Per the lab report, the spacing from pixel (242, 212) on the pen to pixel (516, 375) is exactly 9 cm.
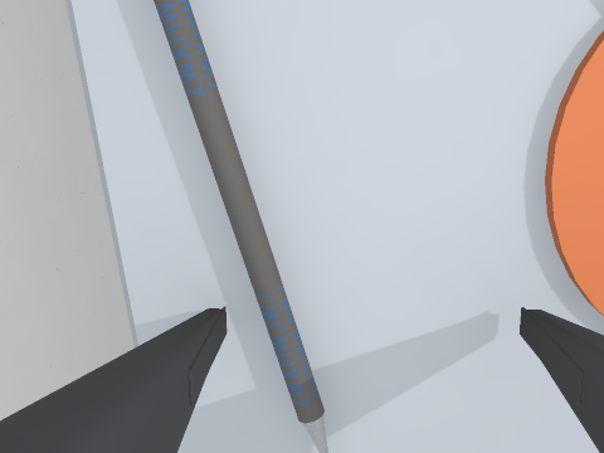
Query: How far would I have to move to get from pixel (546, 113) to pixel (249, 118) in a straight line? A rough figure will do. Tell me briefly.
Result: Straight-line distance, pixel (546, 113) to pixel (249, 118): 8 cm.
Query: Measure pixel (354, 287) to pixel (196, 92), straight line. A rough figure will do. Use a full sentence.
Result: Going straight from pixel (354, 287) to pixel (196, 92) covers 6 cm.
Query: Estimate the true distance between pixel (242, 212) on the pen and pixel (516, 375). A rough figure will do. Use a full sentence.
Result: From pixel (242, 212) on the pen to pixel (516, 375) it is 9 cm.
